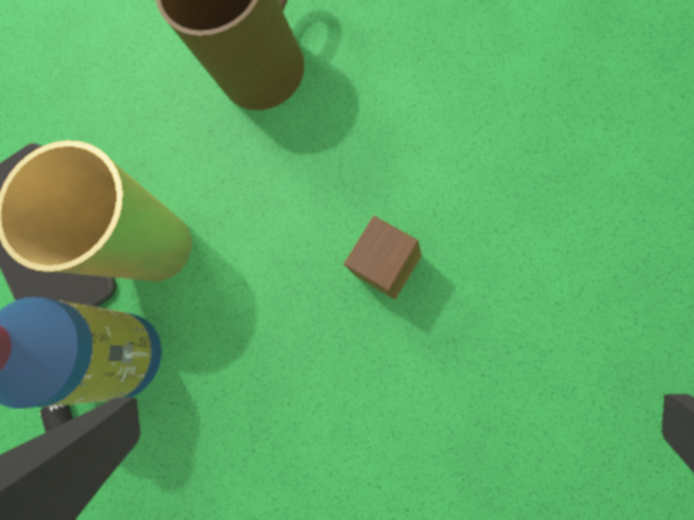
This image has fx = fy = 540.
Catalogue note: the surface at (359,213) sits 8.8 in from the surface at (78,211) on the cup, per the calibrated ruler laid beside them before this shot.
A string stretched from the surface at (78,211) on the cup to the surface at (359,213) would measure 8.8 in.
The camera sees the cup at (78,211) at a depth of 17.3 in.
